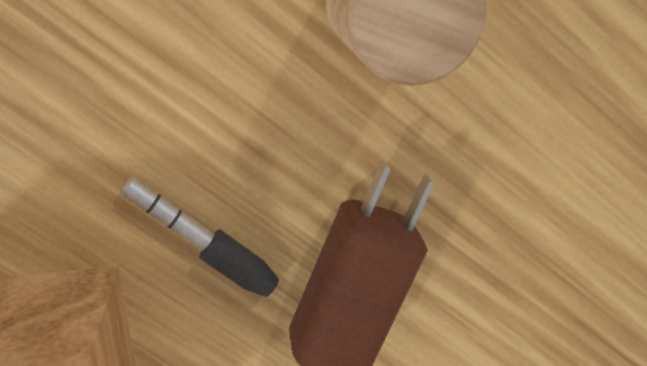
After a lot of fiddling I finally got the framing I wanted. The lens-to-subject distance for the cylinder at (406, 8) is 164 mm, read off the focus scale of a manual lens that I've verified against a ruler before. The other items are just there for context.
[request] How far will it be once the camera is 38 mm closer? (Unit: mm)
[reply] 126 mm.
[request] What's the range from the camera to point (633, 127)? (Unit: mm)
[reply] ~227 mm.
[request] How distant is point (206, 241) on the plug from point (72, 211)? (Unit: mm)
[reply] ~41 mm.
